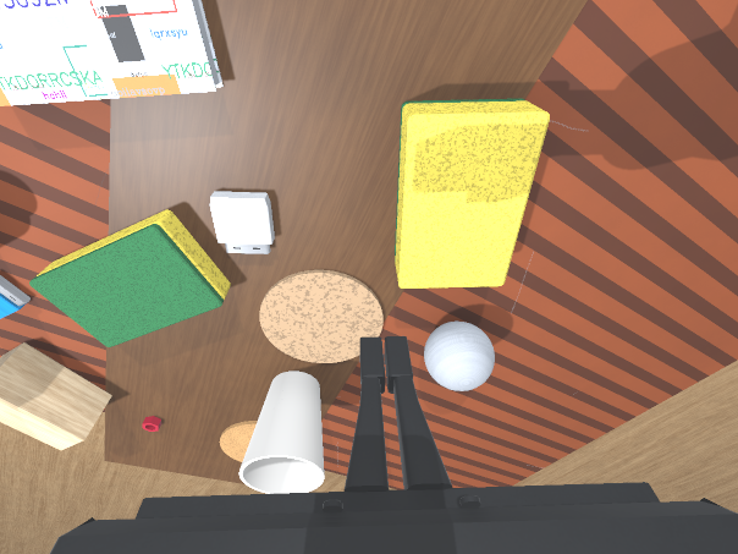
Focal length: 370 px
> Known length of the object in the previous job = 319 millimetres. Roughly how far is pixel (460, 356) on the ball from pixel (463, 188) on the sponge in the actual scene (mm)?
131 millimetres.
